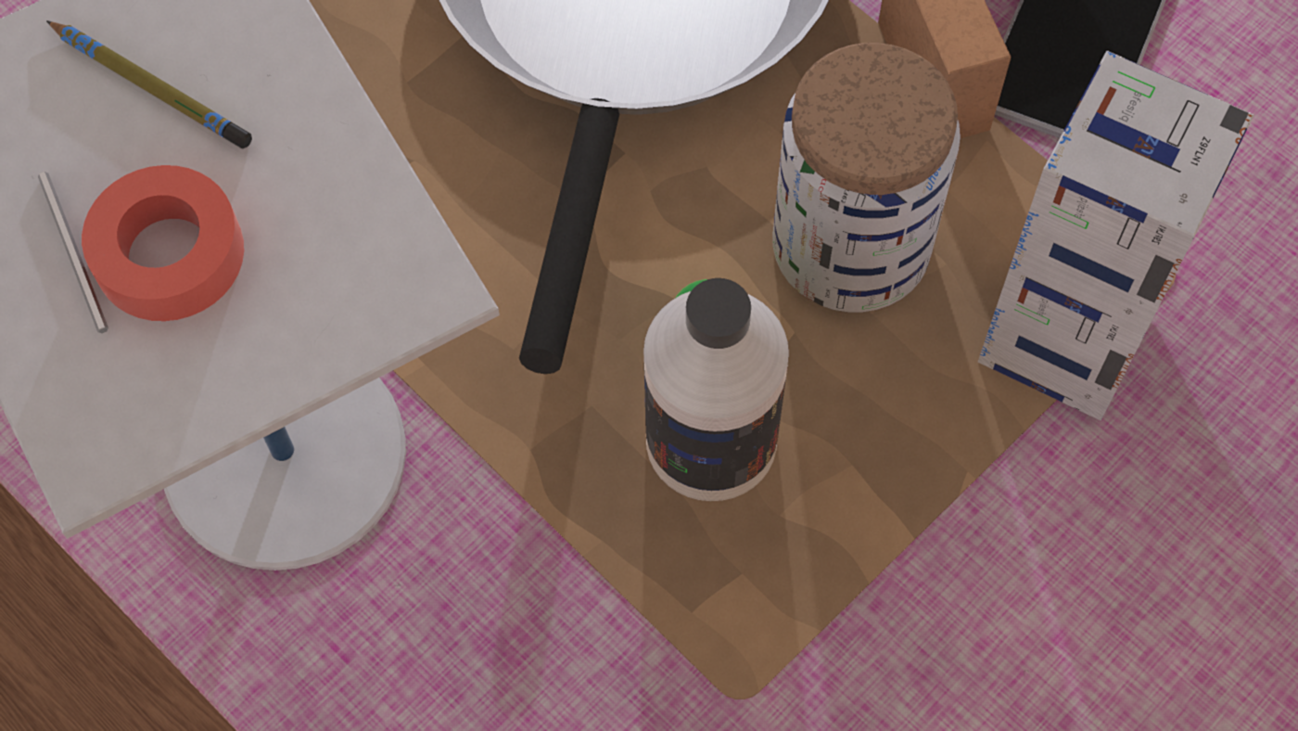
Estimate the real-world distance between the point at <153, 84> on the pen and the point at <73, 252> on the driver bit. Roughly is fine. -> 0.08 m
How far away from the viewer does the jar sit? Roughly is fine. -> 0.95 m
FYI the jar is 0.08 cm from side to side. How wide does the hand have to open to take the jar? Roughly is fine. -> It looks closer to 0.08 m, so I'd double-check that 0.08 cm.
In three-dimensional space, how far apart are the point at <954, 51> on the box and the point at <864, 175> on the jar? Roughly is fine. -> 0.14 m
